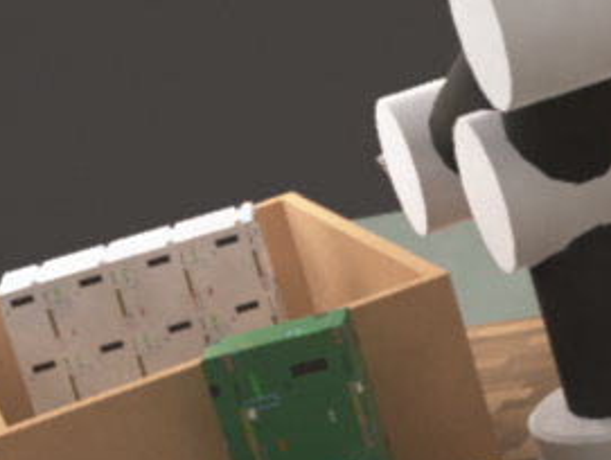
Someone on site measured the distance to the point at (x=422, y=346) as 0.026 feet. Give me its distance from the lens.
Roughly 4.3 feet. The 0.026 feet figure must have the wrong number or unit.
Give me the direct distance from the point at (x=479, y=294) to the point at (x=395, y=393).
12.7 feet.
